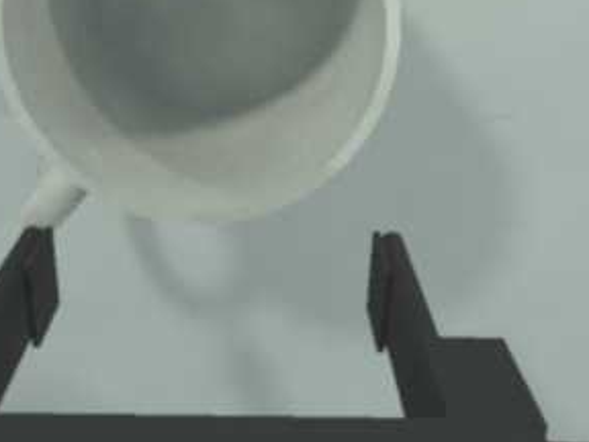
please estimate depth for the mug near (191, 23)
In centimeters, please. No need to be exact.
That's 23 centimeters.
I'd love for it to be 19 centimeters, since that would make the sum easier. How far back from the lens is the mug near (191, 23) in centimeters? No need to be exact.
I'd say 23 centimeters.
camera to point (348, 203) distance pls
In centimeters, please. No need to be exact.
That's 27 centimeters.
